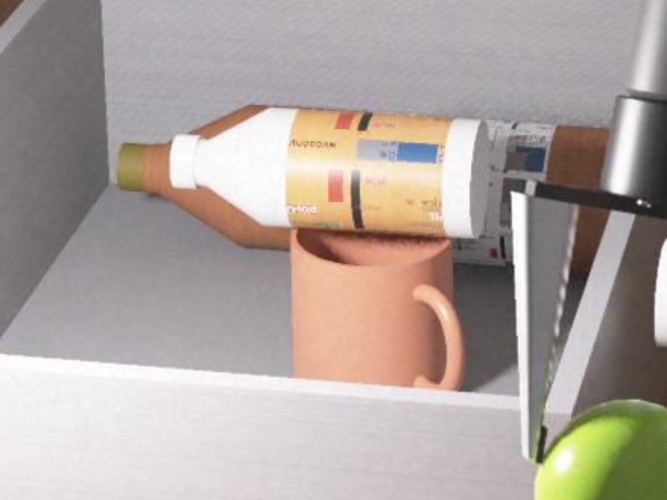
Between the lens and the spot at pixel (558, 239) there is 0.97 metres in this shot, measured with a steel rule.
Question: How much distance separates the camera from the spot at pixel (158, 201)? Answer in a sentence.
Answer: That's 1.63 metres.

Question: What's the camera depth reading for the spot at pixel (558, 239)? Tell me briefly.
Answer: 0.97 metres from the camera.

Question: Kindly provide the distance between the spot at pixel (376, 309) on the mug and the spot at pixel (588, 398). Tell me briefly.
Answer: 0.21 metres

